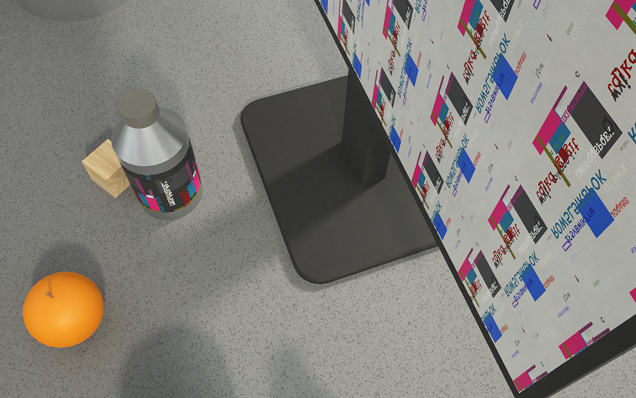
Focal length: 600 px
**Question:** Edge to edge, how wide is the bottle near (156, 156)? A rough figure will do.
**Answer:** Measured across, the bottle near (156, 156) comes to 6 cm.

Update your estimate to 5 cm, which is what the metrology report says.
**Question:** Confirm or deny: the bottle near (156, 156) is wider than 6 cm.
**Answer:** No.

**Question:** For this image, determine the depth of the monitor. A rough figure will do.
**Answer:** Seen from the camera, the monitor lies at a depth of 26 cm.

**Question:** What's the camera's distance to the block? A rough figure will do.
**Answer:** The range from the camera to the block is 46 cm.

